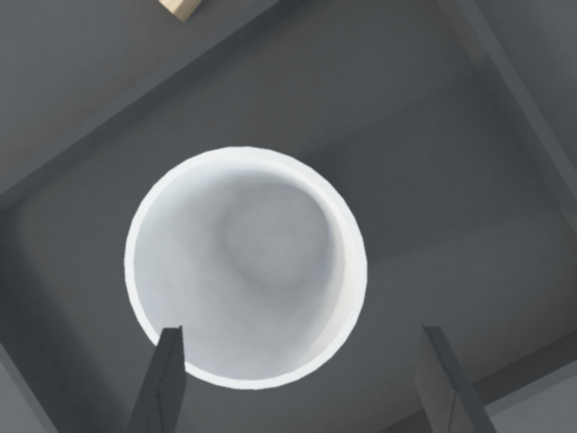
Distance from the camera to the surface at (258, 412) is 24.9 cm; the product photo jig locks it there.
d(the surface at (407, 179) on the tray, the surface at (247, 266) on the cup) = 8.5 cm
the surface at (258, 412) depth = 24.9 cm
